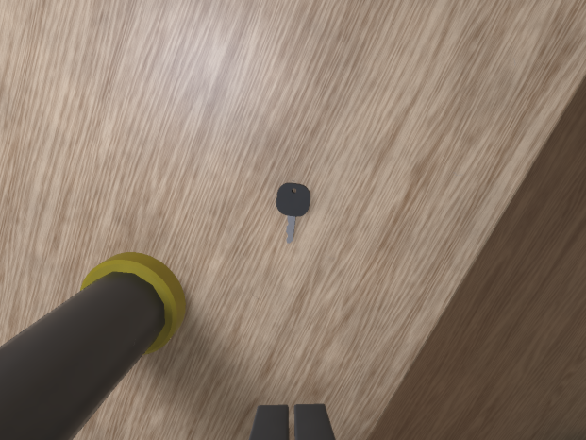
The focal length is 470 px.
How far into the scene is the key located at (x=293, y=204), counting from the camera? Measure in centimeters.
37.5 centimetres

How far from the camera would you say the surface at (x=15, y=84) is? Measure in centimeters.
39 centimetres

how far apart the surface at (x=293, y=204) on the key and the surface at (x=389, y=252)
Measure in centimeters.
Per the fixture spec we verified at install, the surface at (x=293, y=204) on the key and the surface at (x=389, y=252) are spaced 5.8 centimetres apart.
5.8 centimetres

